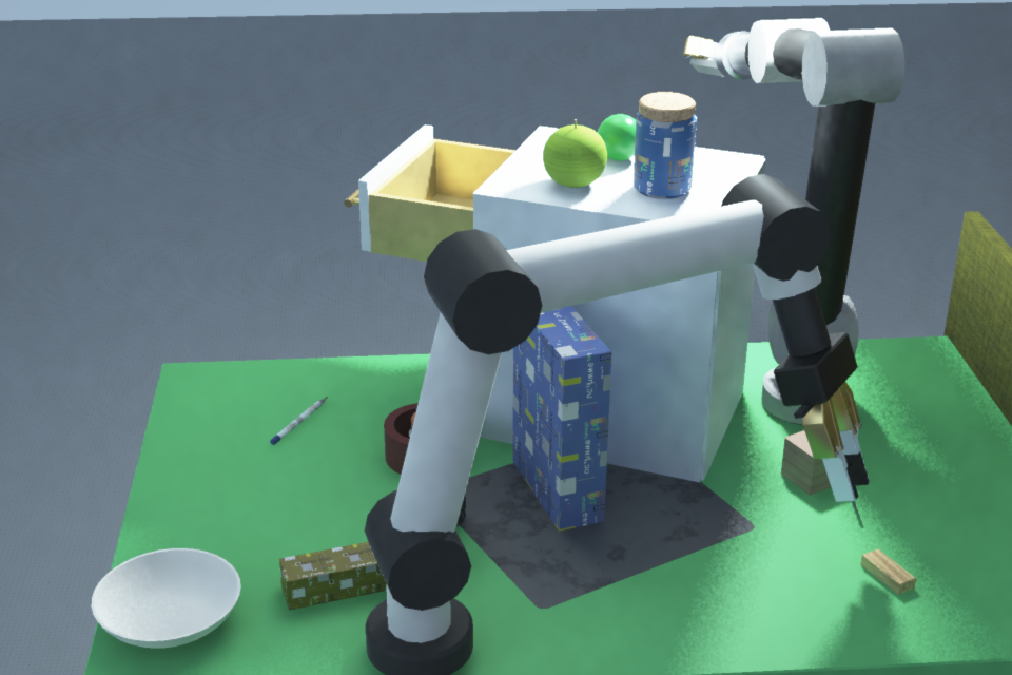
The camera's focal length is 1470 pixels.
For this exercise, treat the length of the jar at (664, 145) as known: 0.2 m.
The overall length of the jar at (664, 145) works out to 0.2 m.
